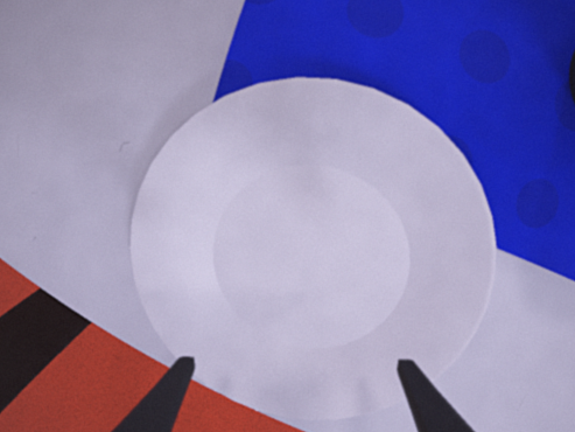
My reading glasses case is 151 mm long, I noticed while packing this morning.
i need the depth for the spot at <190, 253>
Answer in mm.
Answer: 184
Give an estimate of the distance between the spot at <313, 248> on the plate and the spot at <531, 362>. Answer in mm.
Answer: 150
